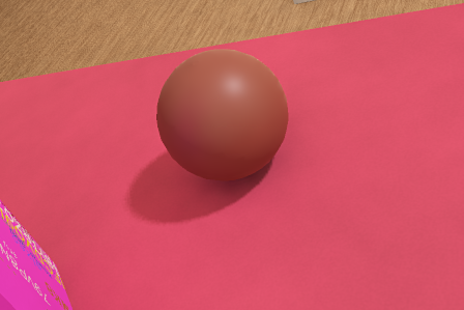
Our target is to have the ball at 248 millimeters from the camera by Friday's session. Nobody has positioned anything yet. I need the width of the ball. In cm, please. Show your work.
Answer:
Distance ~ 18.8 cm
Edge pixels: (170, 75), (275, 154)
Size in the image = sqrt((275 - 170)**2 + (154 - 75)**2) = 131 px
Focal length ~ 600 px
Actual size = distance * size in the image / focal length = 18.8 * 131 / 600 = 4.1 cm
